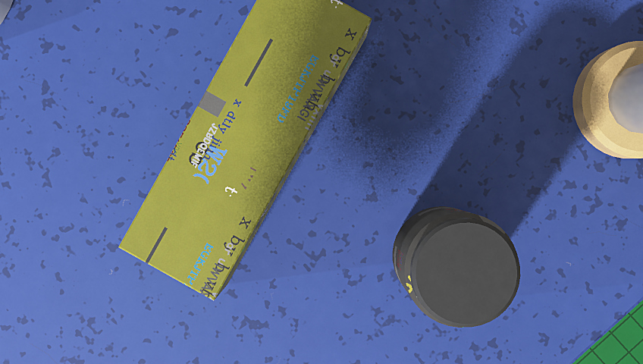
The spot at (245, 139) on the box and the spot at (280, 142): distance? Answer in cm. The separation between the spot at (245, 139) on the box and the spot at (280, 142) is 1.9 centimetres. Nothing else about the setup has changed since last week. 1.9 centimeters.
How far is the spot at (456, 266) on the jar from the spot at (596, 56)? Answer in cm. 20.4 centimeters.
